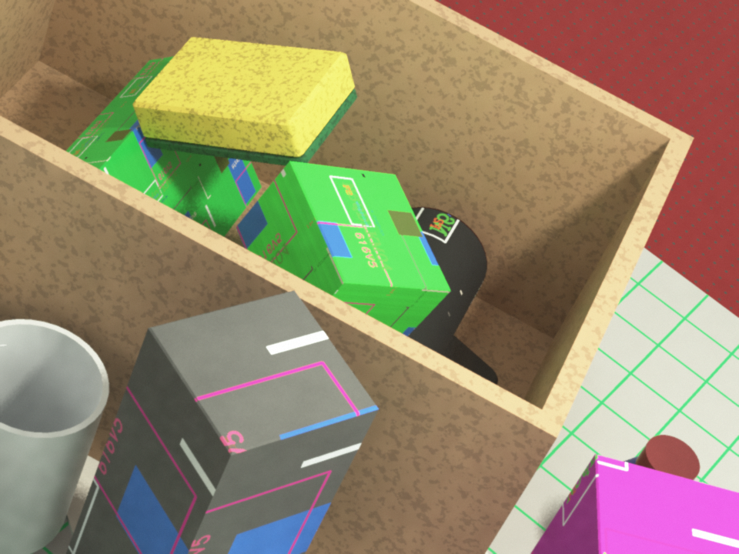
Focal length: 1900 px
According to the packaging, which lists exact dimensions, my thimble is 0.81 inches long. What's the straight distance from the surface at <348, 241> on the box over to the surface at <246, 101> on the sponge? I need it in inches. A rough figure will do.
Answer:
Just about 4 inches.
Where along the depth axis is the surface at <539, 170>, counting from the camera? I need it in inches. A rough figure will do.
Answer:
Around 42 inches.
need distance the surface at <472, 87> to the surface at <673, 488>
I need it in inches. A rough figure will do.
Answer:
13 inches or so.
